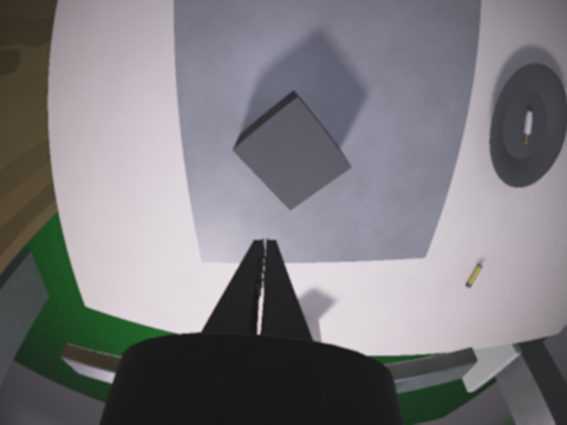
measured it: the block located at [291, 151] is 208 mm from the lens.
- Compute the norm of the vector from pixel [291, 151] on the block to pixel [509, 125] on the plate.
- 258 mm
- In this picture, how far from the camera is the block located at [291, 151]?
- 208 mm
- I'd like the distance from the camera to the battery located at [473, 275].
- 351 mm
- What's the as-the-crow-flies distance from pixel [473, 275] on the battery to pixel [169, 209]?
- 431 mm
